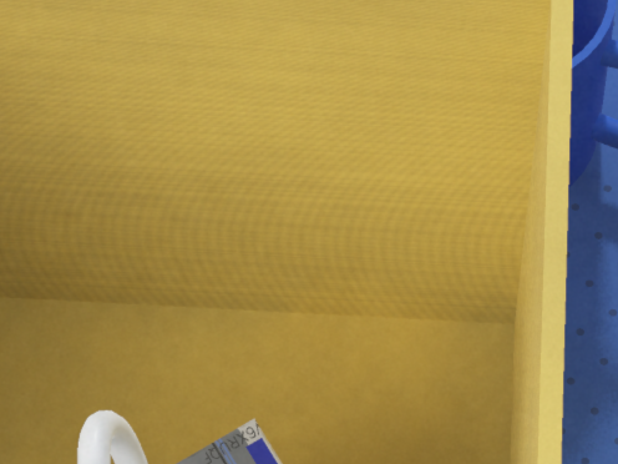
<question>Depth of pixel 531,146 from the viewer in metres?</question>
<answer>1.43</answer>
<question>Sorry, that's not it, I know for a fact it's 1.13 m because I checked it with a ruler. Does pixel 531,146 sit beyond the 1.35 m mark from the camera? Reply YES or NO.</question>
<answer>NO</answer>
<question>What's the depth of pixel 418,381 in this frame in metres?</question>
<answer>1.2</answer>
